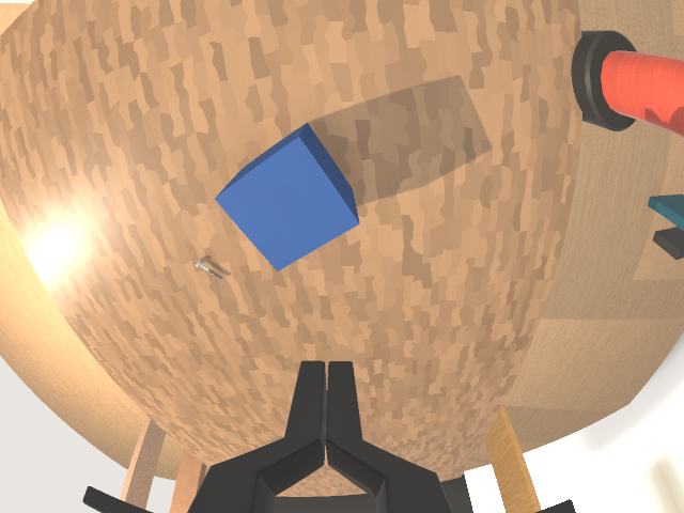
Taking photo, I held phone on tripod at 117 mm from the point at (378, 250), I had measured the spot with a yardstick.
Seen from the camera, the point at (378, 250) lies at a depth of 117 mm.
